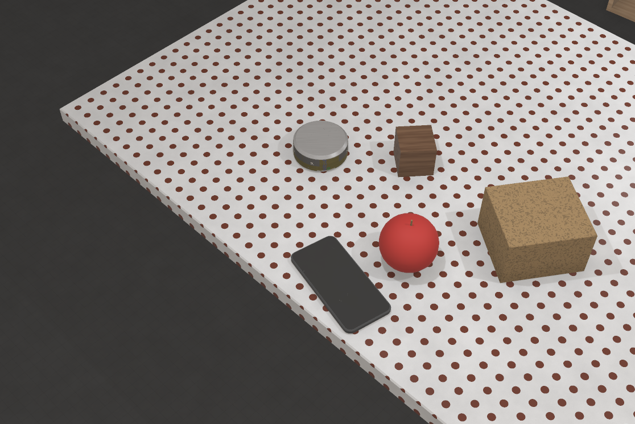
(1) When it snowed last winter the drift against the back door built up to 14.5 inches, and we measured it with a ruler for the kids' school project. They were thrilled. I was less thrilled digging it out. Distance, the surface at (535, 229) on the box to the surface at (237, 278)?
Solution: About 43.7 inches, straight-line.
